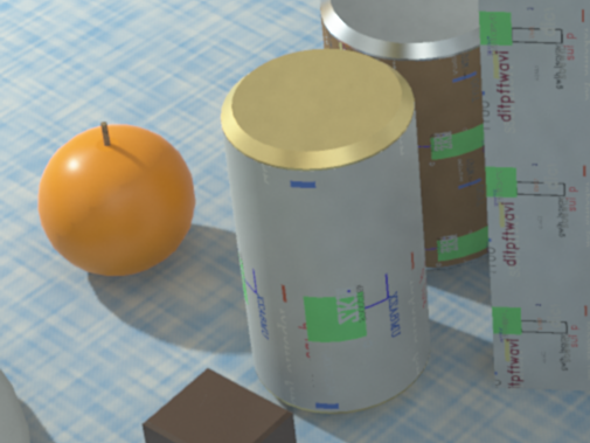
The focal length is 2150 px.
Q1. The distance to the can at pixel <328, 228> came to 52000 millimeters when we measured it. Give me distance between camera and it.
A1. It looks closer to 724 millimeters, so I'd double-check that 52000 millimeters.

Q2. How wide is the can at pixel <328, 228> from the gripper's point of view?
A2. approx. 64 millimeters

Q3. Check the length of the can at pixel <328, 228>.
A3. approx. 133 millimeters

